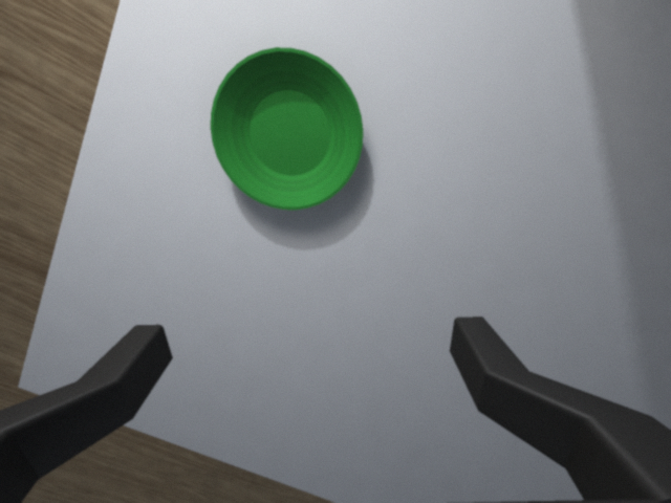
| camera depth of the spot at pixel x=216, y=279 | 38.8 cm |
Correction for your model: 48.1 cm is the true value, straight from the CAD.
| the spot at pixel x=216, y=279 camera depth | 48.1 cm |
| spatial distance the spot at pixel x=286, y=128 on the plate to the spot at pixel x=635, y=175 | 45.4 cm |
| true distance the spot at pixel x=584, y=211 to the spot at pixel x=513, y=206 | 9.8 cm |
